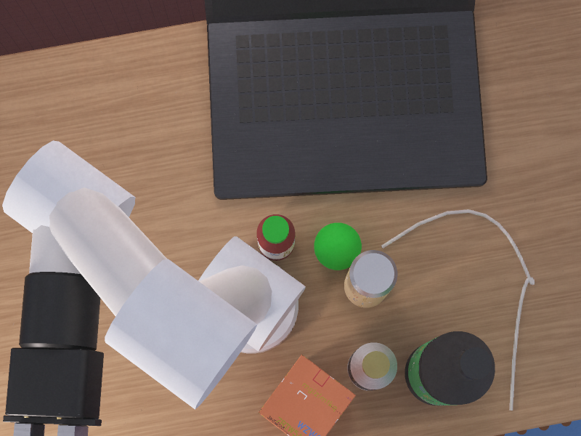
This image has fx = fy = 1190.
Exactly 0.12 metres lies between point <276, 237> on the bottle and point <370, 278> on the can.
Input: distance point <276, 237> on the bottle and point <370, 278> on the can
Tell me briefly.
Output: Straight line: 0.12 metres.
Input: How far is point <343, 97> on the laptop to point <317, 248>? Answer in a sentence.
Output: I get 0.2 metres.
